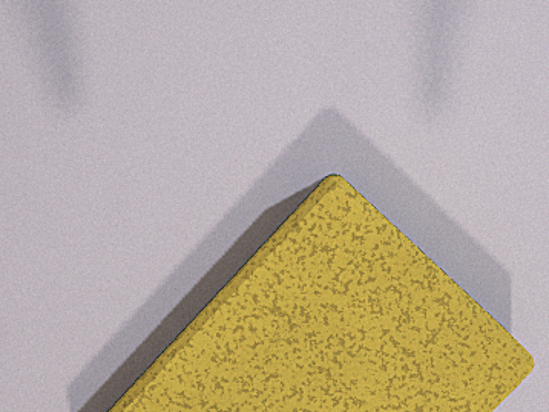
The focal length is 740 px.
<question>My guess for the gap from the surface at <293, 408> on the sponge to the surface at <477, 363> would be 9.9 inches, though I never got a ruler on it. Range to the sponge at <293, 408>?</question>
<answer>around 7.2 inches</answer>
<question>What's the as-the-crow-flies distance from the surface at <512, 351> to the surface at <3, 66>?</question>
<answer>around 6 inches</answer>
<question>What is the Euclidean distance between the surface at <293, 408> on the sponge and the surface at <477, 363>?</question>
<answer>around 1.9 inches</answer>
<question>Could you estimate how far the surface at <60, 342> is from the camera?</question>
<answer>around 8.2 inches</answer>
